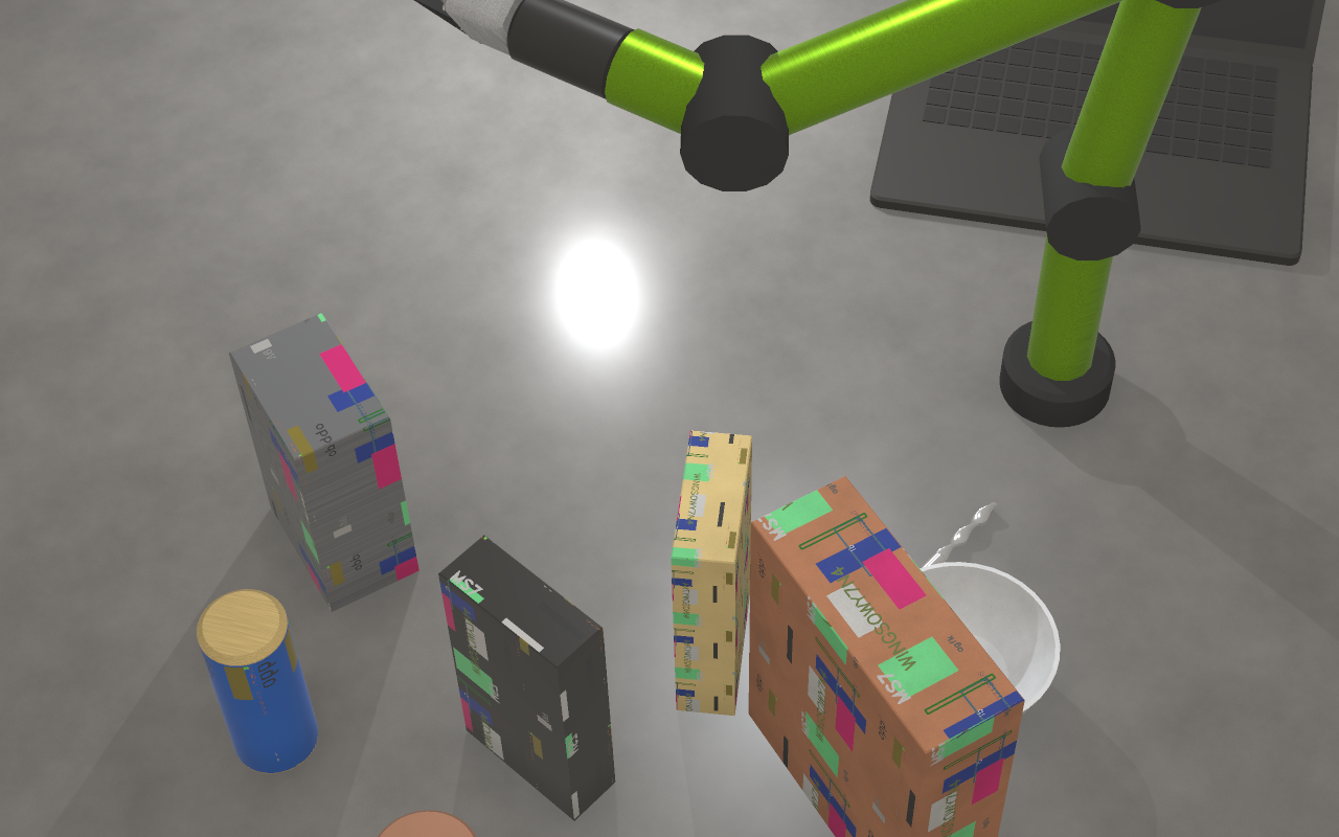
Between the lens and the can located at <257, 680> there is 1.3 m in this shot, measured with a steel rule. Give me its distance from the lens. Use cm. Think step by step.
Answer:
Distance from the camera = 130.0 cm, as given
There's nothing to calculate: the depth is 130.0 cm.
